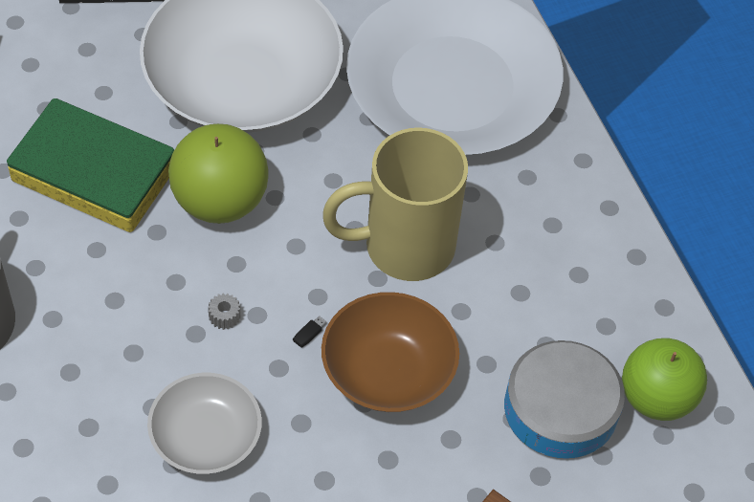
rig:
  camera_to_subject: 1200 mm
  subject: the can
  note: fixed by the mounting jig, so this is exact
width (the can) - 84 mm
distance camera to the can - 1200 mm
